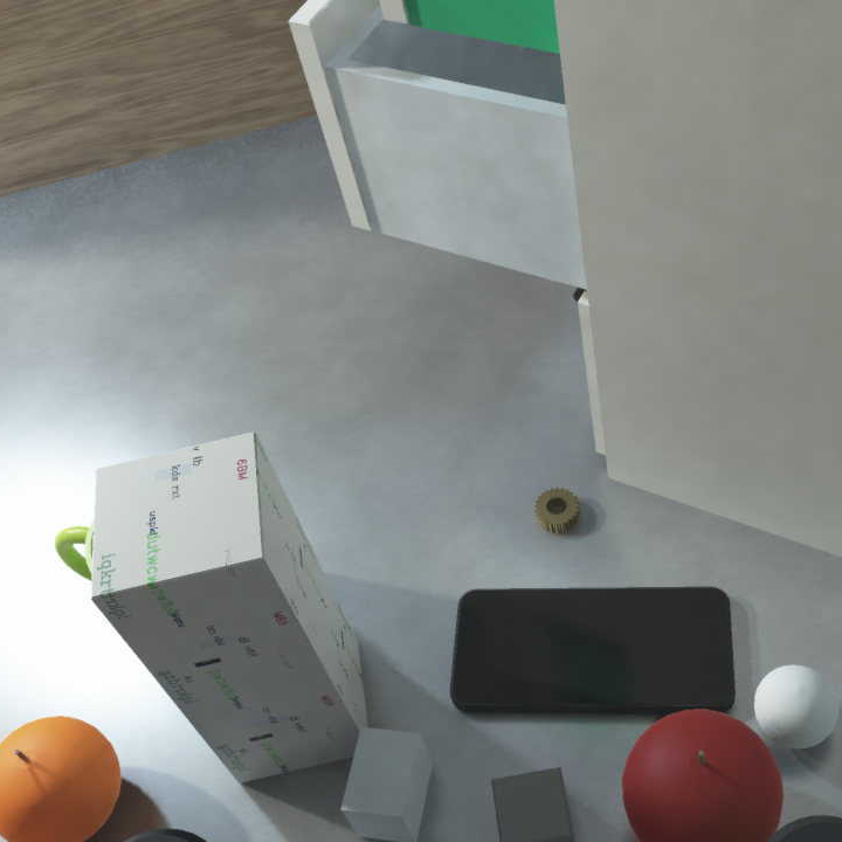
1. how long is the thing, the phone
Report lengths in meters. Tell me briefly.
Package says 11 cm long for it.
0.11 m end to end.
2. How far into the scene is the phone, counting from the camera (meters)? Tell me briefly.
The depth is 0.477 m.
